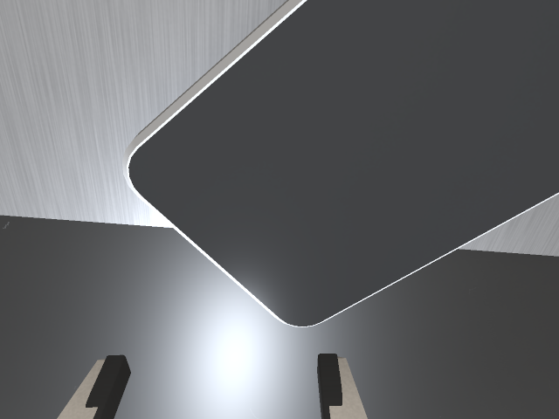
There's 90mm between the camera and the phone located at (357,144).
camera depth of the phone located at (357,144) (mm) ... 90
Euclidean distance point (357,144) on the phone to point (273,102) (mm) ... 22
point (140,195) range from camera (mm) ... 96
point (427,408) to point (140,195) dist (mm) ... 147
